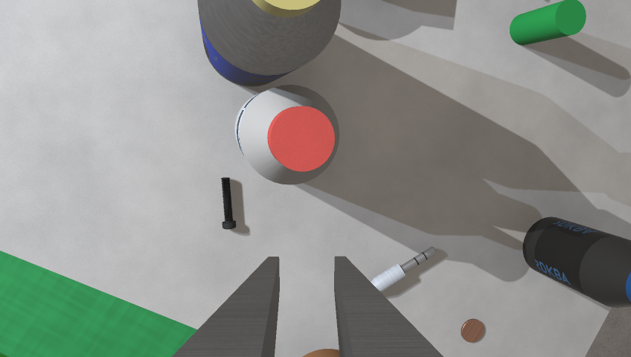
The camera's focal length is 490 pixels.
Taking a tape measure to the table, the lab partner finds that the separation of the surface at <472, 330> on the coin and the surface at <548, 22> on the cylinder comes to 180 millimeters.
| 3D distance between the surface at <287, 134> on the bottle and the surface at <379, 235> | 127 millimeters |
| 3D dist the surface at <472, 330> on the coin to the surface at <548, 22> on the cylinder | 180 millimeters |
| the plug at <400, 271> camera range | 276 millimeters |
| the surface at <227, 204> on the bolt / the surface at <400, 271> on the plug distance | 103 millimeters |
